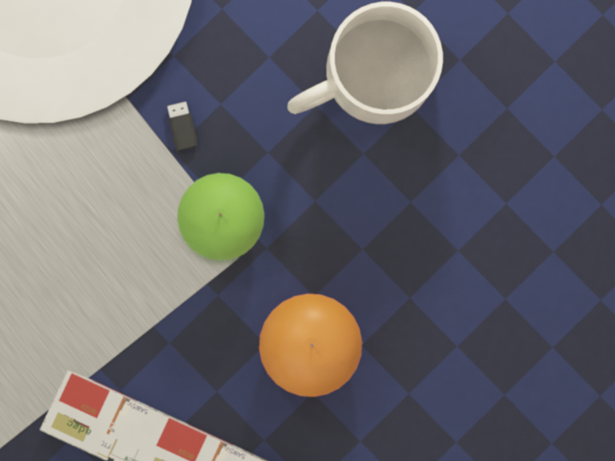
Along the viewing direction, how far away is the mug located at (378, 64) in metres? about 1.95 m
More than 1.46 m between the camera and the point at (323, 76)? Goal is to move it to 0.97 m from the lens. yes
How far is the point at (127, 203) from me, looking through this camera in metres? about 1.94 m
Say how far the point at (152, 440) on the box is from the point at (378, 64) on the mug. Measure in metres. about 0.32 m
